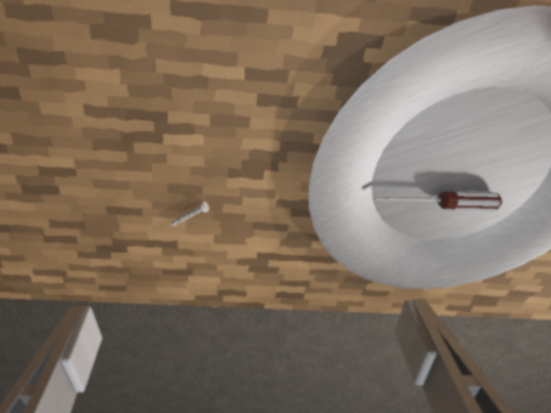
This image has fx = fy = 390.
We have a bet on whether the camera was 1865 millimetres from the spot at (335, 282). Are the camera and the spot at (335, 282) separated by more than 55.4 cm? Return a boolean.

false

